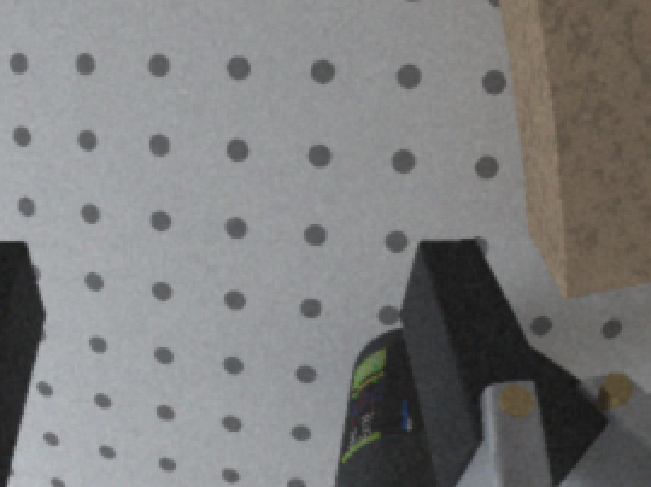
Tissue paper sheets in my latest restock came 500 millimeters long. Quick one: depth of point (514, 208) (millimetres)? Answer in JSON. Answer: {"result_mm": 271}
